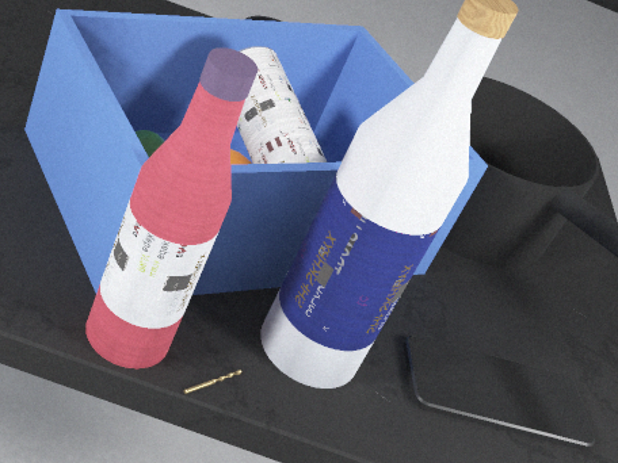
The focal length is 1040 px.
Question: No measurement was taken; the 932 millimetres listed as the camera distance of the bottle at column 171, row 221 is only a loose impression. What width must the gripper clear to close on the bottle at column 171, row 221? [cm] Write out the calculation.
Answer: Depth ≈ 63.6 cm
Edge pixels: (133, 190), (220, 225)
Size in the image = √((220 - 133)² + (225 - 190)²) = 94 px
True size = depth × size in the image / focal length = 63.6 × 94 / 1040 = 5.7 cm
